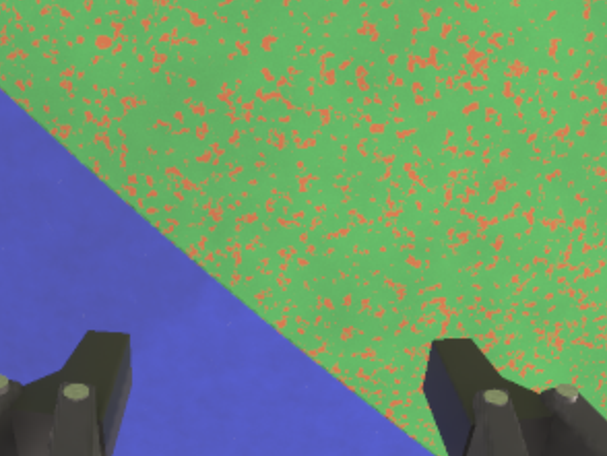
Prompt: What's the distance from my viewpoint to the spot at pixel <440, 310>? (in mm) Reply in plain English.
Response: The range from the camera to the spot at pixel <440, 310> is 252 millimetres.

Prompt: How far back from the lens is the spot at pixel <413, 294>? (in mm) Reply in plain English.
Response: The range from the camera to the spot at pixel <413, 294> is 249 millimetres.

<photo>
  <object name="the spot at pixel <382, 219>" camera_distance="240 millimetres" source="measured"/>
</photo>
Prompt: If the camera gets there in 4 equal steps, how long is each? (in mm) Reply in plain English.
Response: Going by the figure you gave, it's 60 millimetres.

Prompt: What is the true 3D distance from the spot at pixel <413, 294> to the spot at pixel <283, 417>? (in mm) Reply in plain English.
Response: From the spot at pixel <413, 294> to the spot at pixel <283, 417> it is 1283 millimetres.

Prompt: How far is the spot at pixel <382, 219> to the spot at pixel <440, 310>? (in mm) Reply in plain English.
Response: From the spot at pixel <382, 219> to the spot at pixel <440, 310> it is 49 millimetres.

